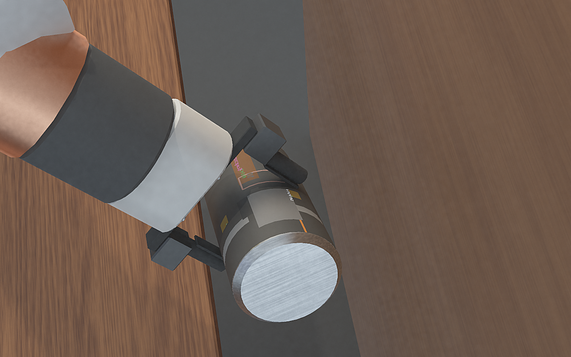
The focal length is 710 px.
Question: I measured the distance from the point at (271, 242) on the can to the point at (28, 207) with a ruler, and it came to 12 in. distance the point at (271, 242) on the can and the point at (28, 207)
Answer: 12 in, going by the figure you gave.

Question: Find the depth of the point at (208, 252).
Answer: That's 17.3 in.

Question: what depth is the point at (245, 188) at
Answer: That's 16.7 in.

